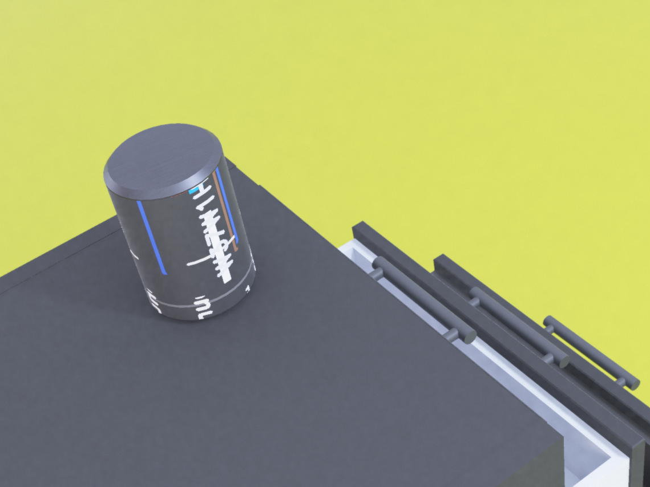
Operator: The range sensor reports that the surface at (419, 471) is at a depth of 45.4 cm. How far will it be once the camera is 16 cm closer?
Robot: 29.4 cm
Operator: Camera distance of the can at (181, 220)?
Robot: 49.8 cm
